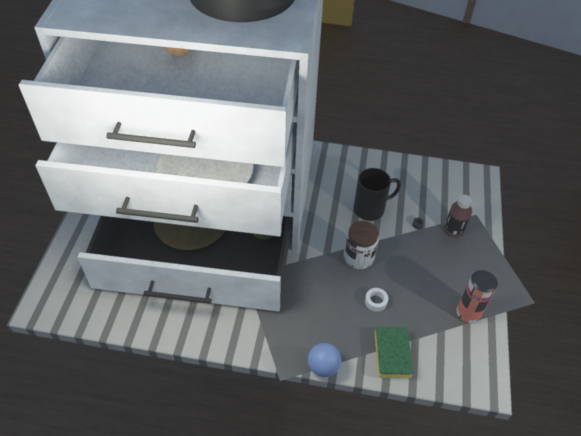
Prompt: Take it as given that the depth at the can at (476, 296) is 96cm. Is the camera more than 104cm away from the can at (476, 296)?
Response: no

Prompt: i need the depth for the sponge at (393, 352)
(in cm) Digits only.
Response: 97

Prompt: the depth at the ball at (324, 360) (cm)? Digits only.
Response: 92

